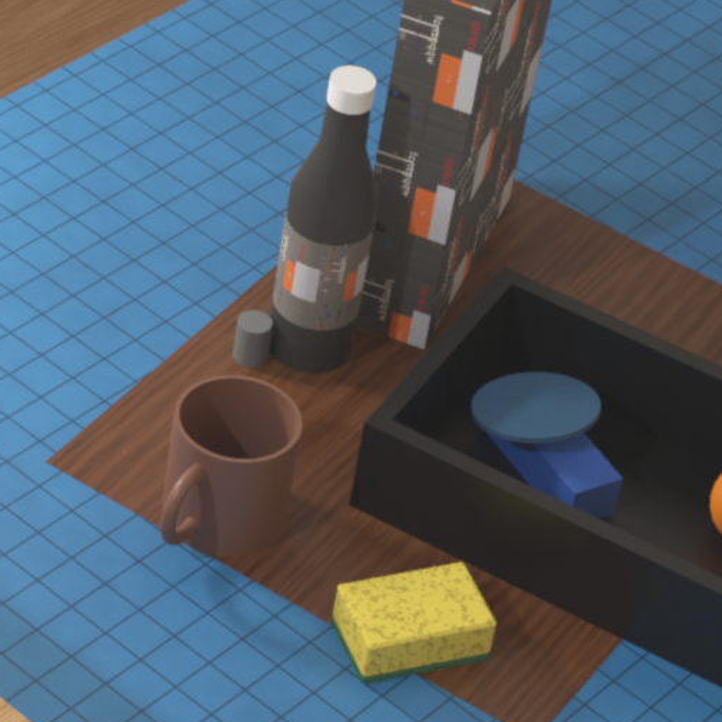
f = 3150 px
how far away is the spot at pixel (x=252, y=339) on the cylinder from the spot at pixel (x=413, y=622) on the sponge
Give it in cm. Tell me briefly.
It comes to 28 cm.
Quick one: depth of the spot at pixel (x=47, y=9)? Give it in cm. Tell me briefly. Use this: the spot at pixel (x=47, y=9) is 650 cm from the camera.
650 cm from the camera.
